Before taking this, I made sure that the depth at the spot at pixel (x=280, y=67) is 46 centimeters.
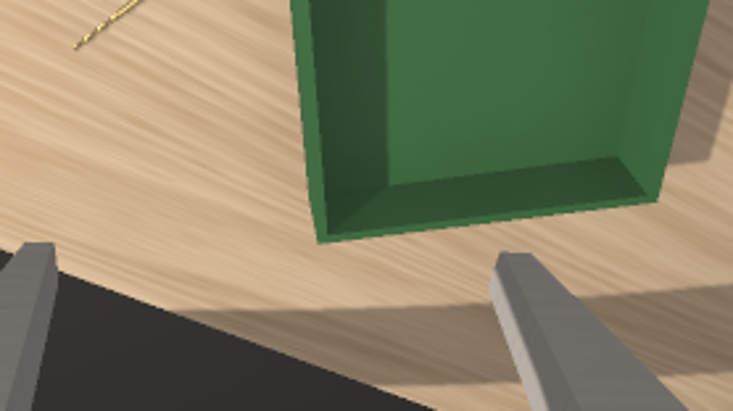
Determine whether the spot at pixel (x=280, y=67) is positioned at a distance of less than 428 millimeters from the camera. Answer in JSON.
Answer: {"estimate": false}
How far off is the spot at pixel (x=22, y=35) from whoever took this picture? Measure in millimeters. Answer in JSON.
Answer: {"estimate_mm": 410}
